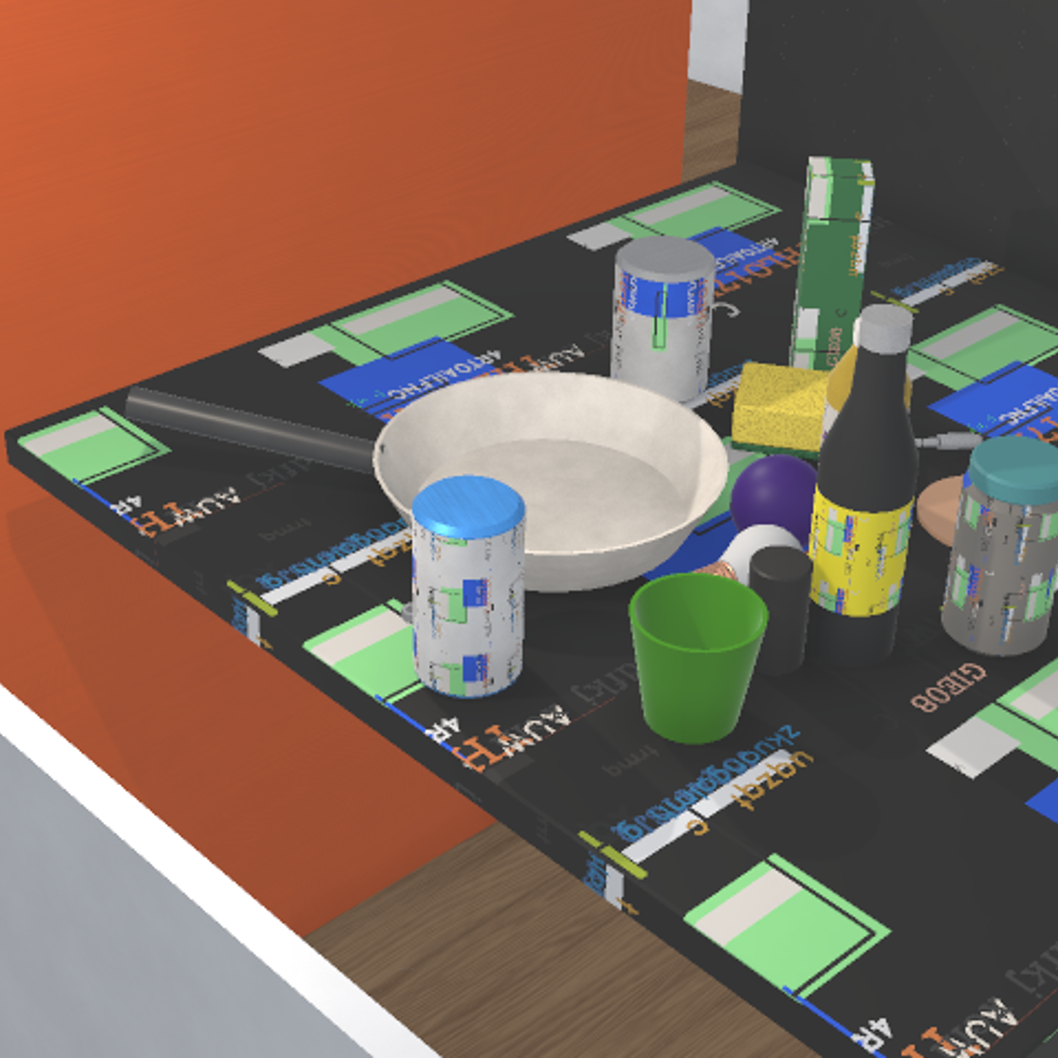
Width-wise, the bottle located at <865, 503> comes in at 0.2 feet.
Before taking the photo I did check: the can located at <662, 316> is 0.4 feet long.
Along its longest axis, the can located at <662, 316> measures 0.4 feet.
